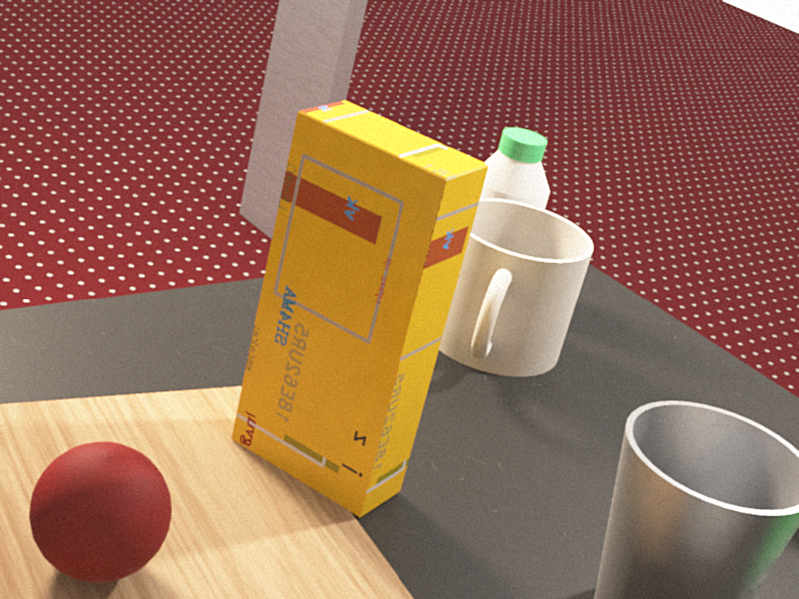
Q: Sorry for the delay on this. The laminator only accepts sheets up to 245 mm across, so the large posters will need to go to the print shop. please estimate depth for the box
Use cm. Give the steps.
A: Physical size ~ 18.6 cm
Edge pixels: (300, 481), (397, 123)
Apparent size = sqrt((397 - 300)**2 + (481 - 123)**2) = 371 px
Focal length ~ 1350 px
Depth = focal length * physical size / apparent size = 1350 * 18.6 / 371 = 67.7 cm
